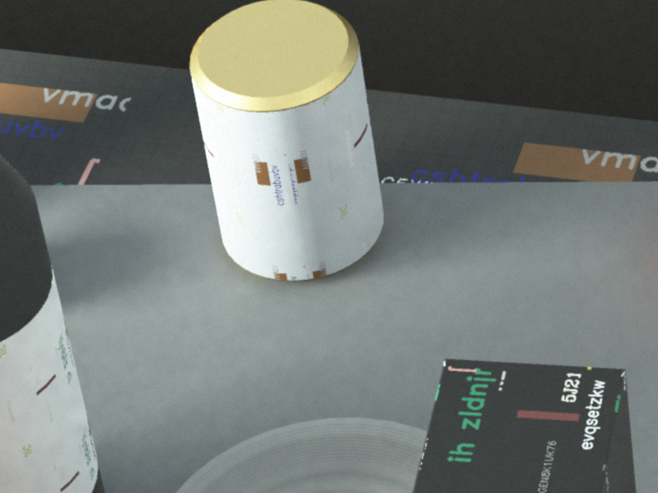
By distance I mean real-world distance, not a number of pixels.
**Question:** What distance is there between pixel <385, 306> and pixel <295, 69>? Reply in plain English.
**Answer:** The distance is about 0.12 meters.

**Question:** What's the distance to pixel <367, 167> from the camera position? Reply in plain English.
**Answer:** 1.6 meters, roughly.

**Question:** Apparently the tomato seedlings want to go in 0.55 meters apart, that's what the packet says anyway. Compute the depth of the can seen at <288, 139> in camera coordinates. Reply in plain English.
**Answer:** Looks like 1.56 meters.

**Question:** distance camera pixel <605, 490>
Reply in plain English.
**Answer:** It's roughly 1.25 meters from the lens.

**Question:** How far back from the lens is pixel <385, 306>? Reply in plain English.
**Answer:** 1.6 meters.

